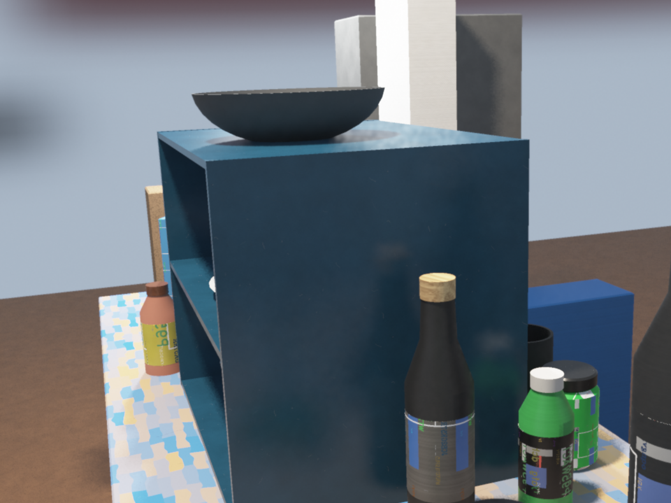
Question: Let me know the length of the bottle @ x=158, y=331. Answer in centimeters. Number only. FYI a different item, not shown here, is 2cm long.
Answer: 12.9

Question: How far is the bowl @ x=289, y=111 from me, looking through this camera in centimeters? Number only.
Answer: 76.2

